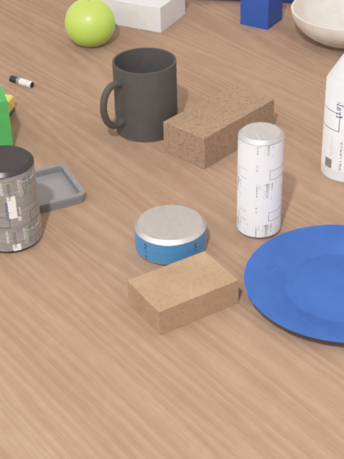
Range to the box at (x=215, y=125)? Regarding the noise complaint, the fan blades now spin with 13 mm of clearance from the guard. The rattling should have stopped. about 1383 mm
